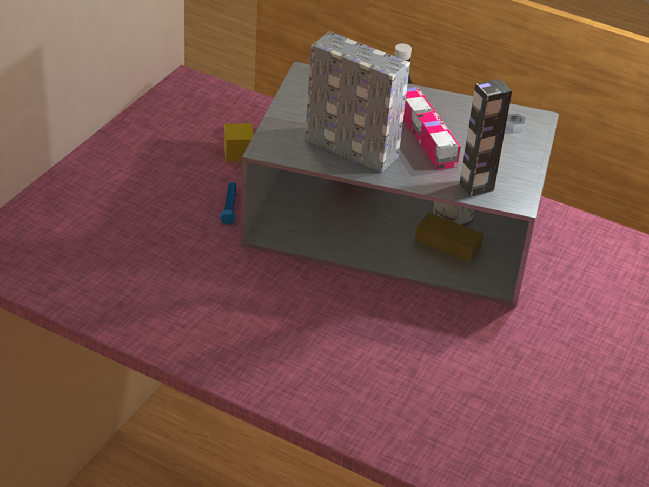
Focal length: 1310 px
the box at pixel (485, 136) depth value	2.1 m.
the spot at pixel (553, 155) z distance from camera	2.8 m.
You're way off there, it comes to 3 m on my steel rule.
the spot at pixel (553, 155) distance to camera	3 m.
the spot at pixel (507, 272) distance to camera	2.4 m.
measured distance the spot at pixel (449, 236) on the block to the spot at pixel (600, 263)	0.3 m.
